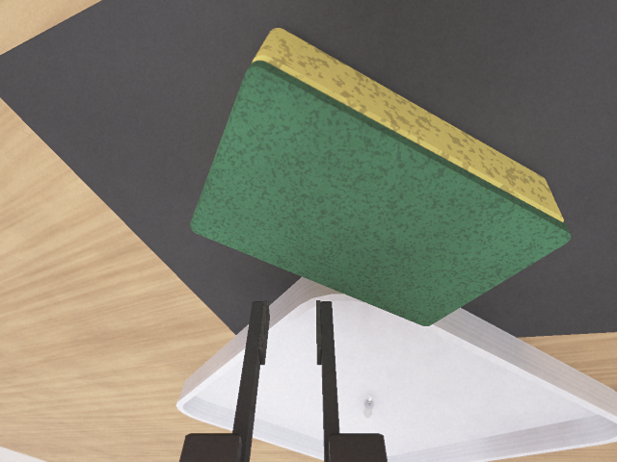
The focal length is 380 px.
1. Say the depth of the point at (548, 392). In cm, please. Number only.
24.6
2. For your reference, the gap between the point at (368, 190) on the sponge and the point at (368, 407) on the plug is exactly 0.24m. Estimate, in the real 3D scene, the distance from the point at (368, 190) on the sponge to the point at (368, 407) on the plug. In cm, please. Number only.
24
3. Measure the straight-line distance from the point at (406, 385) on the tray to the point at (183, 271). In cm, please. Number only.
17.8
